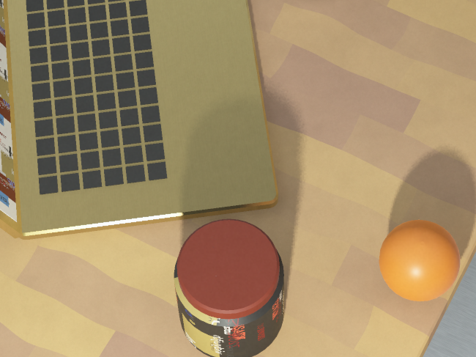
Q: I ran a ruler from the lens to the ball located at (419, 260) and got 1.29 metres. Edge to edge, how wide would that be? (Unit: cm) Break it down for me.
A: Distance from the camera ≈ 129.0 cm (as stated)
Endpoints: (379, 260), (460, 260)
Size in pixels = 460 − 379 = 81 px
Focal length ≈ 1580 px
Actual size = distance from the camera × size in pixels ÷ focal length = 129.0 × 81 ÷ 1580 = 6.6 cm
